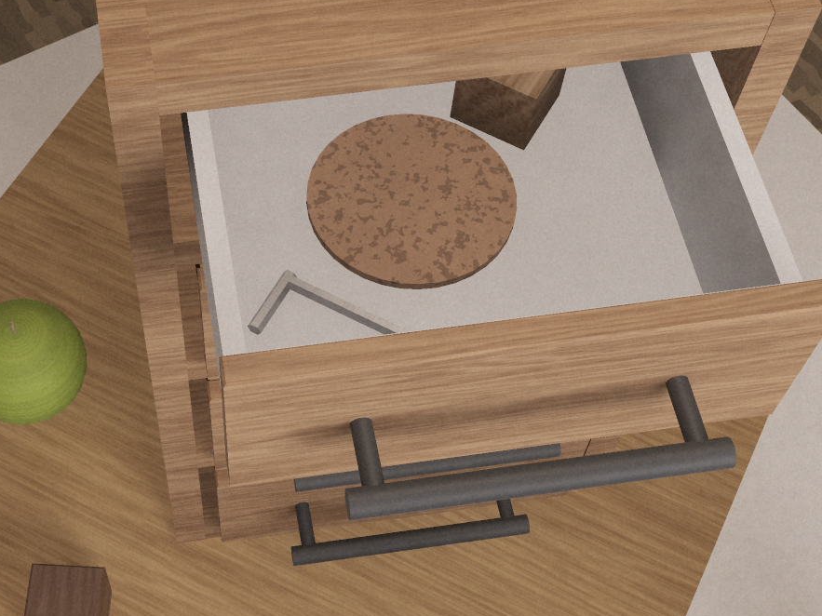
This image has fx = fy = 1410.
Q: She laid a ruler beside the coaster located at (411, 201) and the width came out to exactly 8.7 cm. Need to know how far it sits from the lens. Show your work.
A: Physical size ~ 8.7 cm (as stated)
Edge pixels: (306, 201), (516, 201)
Size in the image = 516 - 306 = 210 px
Depth = focal length * physical size / size in the image = 1410 * 8.7 / 210 = 58.4 cm
